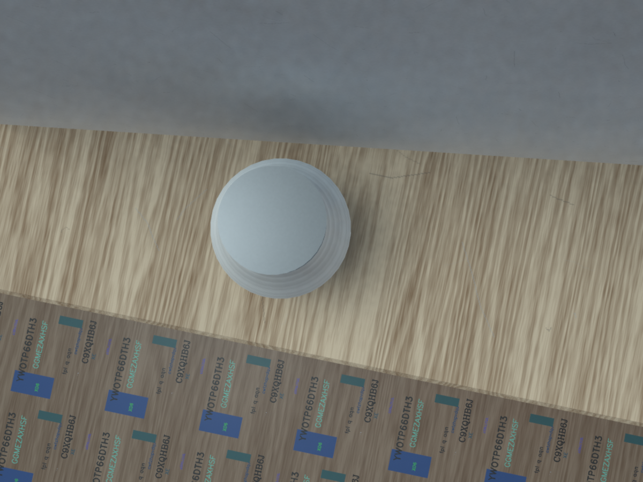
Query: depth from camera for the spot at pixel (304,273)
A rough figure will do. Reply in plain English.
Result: The camera is 22 cm from the spot at pixel (304,273).
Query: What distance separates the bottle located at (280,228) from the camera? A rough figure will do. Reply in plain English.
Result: Estimated at 19 cm.
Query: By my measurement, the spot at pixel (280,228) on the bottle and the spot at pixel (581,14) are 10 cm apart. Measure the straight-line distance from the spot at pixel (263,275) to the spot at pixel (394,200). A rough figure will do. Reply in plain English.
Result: It comes to 14 cm.
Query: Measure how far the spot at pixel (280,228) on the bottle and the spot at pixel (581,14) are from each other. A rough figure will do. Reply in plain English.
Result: Straight line: 10 cm.
